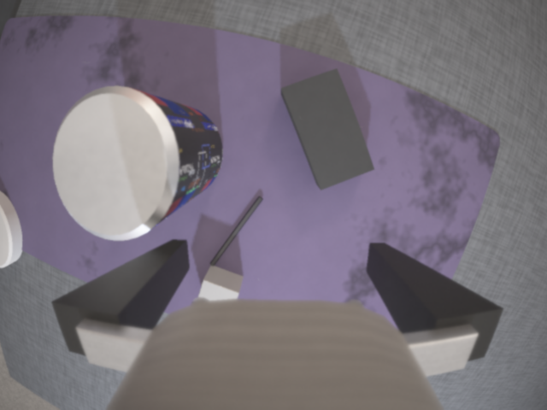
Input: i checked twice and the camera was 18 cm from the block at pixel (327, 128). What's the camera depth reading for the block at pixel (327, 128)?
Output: 18 cm
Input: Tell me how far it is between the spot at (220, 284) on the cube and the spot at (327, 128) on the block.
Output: Around 12.9 cm
